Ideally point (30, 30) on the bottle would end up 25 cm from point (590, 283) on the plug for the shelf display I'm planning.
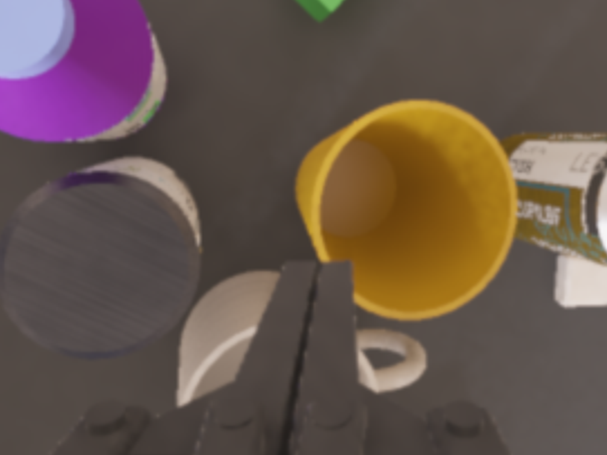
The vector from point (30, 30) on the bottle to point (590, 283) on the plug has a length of 35 cm.
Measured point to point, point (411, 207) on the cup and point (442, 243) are 5 cm apart.
